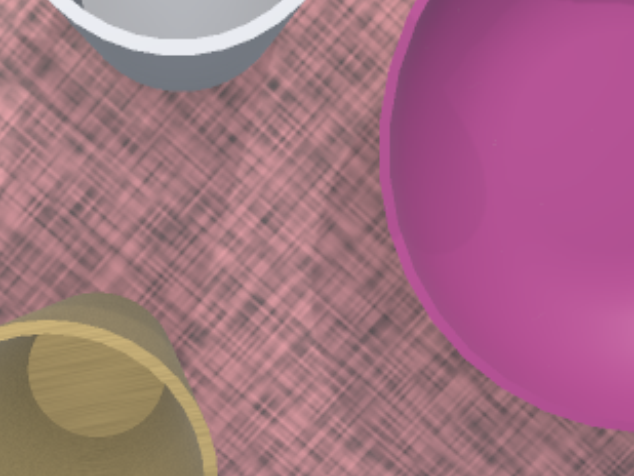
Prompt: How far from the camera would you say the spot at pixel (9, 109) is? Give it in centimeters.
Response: It's roughly 24.5 centimeters from the lens.

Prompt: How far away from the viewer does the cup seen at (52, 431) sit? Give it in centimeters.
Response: 24.9 centimeters or so.

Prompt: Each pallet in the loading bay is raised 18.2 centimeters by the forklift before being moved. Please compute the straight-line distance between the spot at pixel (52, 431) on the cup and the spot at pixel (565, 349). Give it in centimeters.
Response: I'd say 16.6 centimeters.

